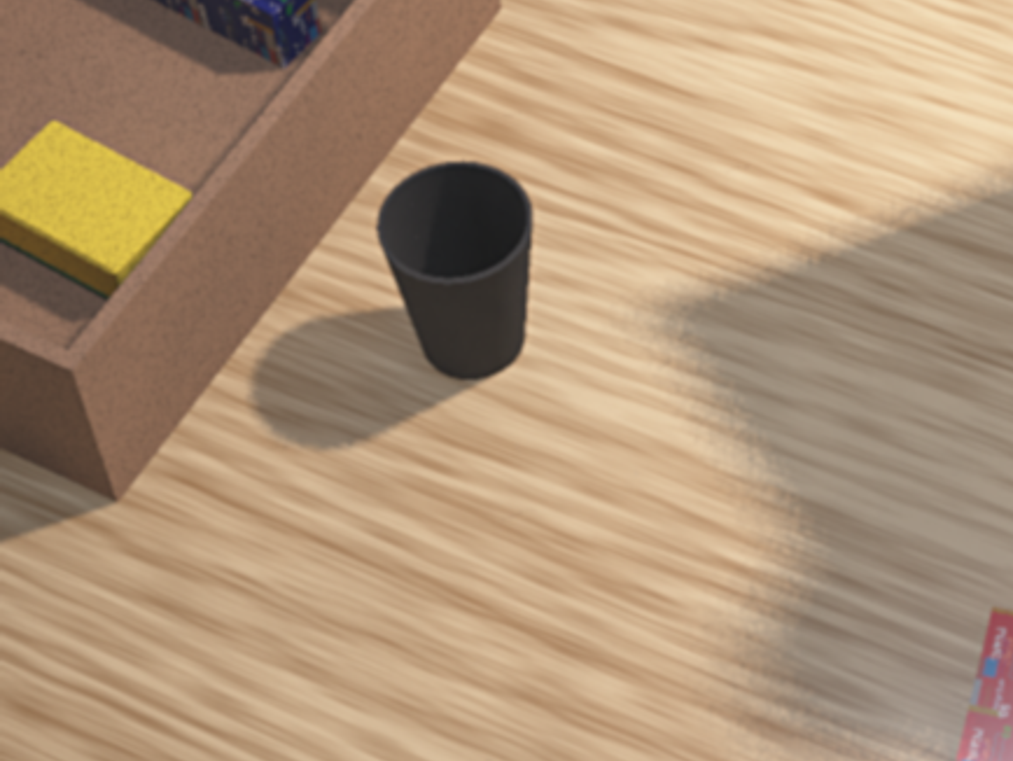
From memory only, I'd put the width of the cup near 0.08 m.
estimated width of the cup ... 0.07 m
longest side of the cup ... 0.12 m
